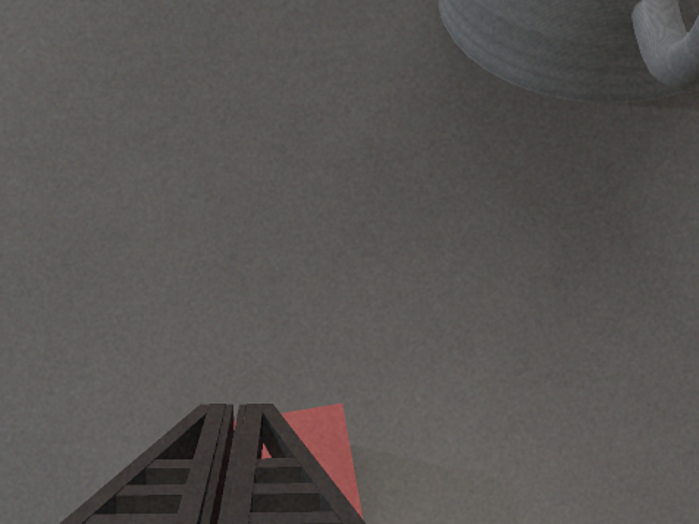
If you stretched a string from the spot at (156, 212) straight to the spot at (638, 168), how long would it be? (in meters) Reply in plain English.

approx 0.112 m

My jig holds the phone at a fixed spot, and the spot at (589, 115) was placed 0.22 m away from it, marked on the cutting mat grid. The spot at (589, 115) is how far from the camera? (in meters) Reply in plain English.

The camera is 0.22 m from the spot at (589, 115).

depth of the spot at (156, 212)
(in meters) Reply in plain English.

0.209 m.

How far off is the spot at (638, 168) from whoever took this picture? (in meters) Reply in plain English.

0.209 m from the camera.

